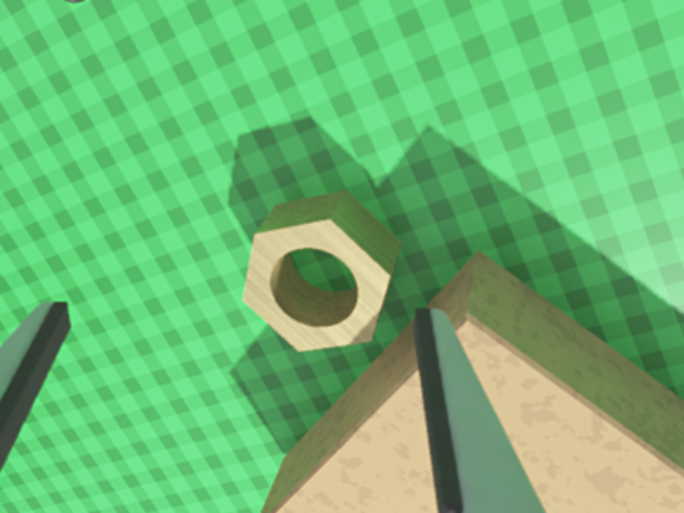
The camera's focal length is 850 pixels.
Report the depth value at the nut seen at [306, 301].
approximately 16.8 cm
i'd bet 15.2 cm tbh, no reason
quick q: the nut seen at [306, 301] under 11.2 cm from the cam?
nope
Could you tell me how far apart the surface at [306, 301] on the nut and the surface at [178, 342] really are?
approximately 3.7 cm
